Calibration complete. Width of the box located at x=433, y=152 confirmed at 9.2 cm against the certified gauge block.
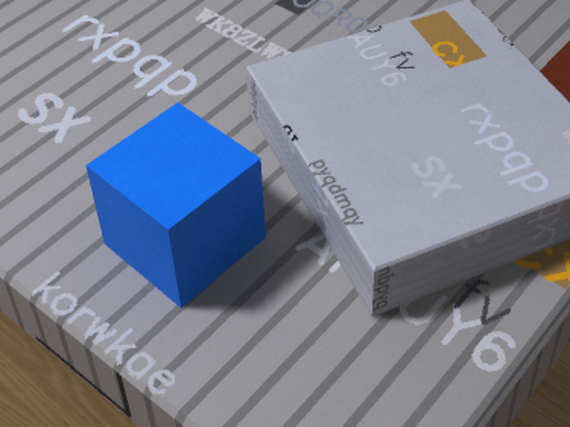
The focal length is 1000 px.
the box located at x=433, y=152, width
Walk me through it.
Real size = 9.2 cm (your figure)
No estimate is needed, so the answer is 9.2 cm.
